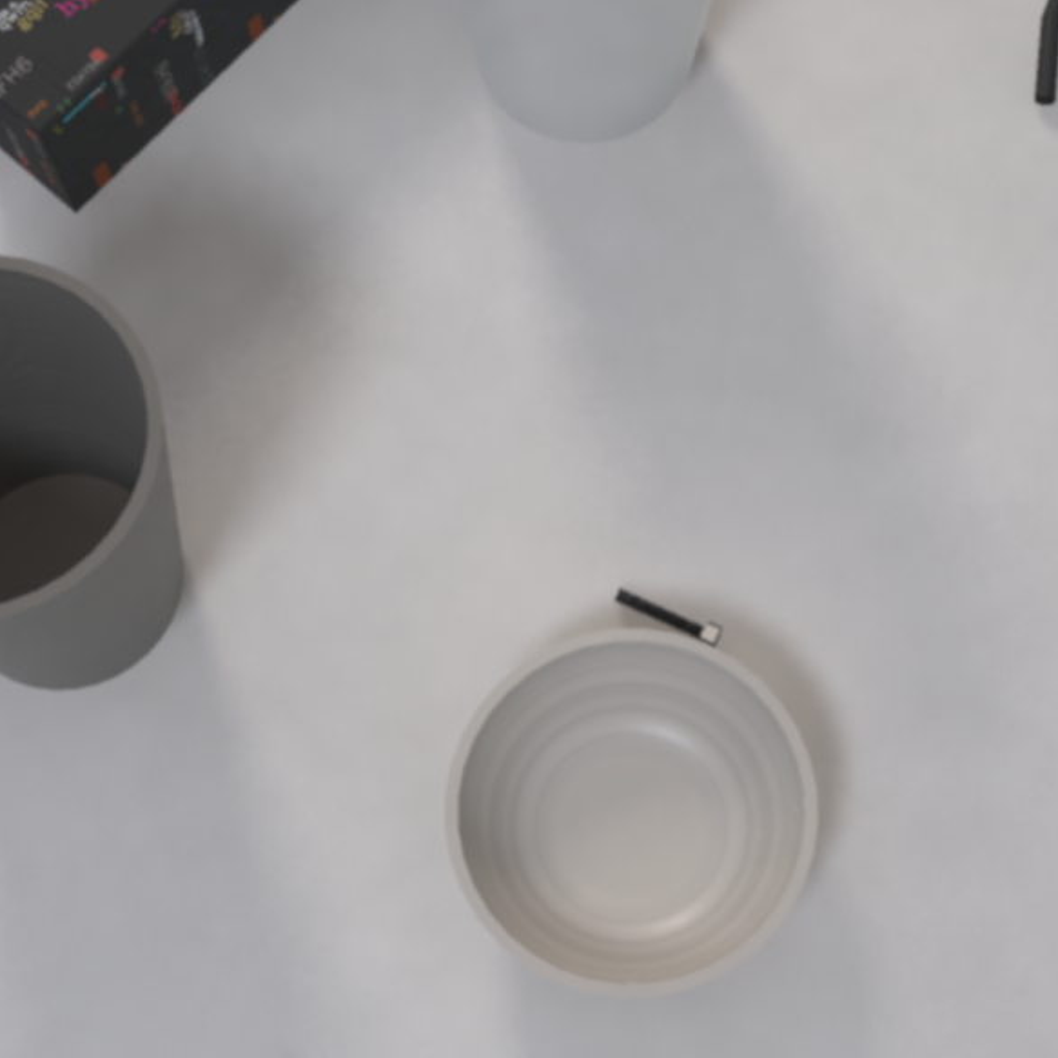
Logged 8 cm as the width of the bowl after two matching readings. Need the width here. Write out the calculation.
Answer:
True size ≈ 8.0 cm, as given
Answer: 8.0 cm
